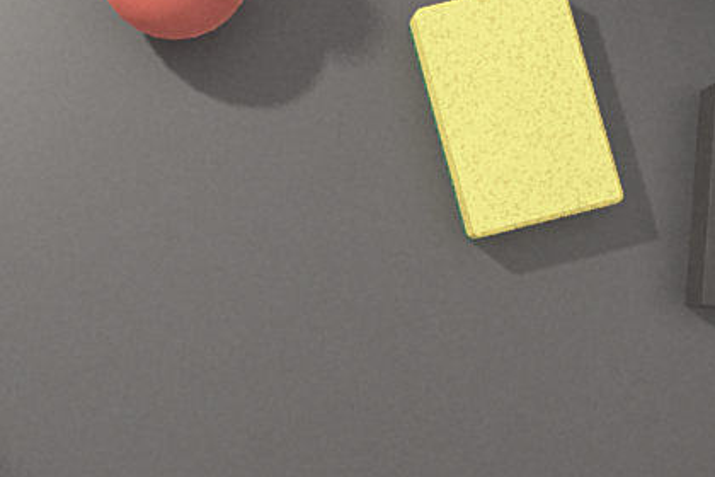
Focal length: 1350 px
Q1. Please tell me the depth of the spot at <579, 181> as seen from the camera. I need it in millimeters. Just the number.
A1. 626

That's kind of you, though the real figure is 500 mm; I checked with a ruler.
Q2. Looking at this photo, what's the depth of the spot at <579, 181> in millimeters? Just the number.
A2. 500

